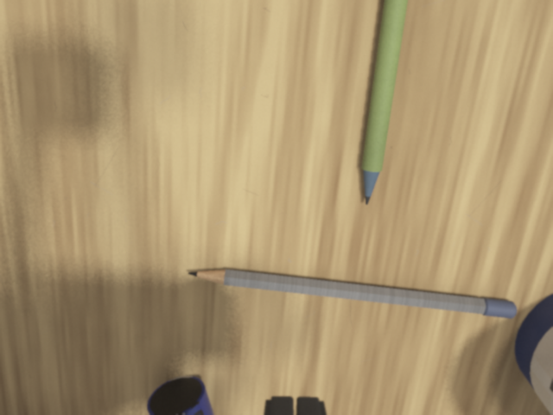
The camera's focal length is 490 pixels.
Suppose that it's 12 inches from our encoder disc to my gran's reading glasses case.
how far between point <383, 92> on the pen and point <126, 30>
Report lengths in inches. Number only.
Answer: 3.7
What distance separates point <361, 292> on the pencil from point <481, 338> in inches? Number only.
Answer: 2.5
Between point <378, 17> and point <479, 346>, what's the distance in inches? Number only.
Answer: 5.8
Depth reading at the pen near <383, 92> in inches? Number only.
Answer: 6.8
